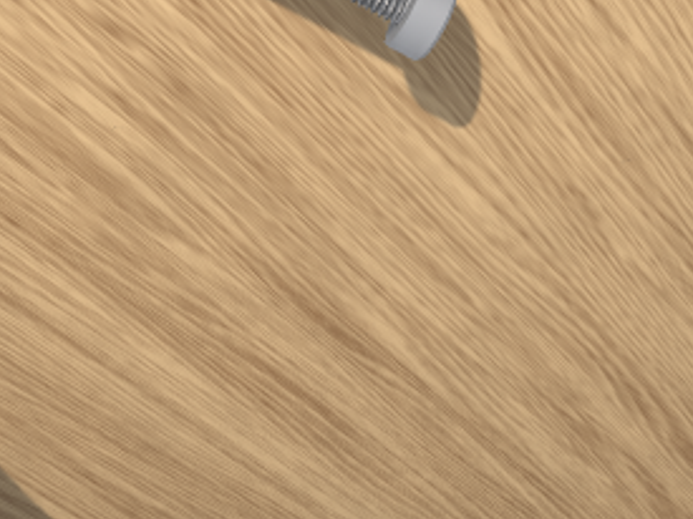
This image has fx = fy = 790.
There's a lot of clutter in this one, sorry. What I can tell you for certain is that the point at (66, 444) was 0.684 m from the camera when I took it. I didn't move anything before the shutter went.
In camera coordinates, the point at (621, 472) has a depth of 0.683 m.
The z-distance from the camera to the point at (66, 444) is 0.684 m.
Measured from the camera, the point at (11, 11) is 0.462 m away.
